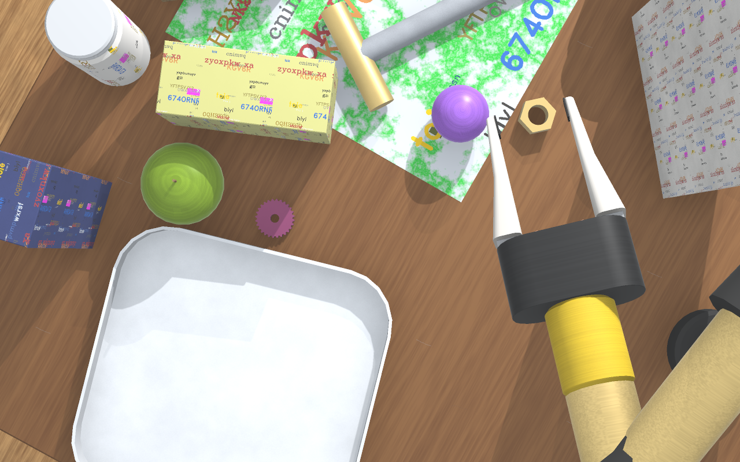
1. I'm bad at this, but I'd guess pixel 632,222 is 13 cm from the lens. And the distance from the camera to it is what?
106.5 cm
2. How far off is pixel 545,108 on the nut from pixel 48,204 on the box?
48.6 cm
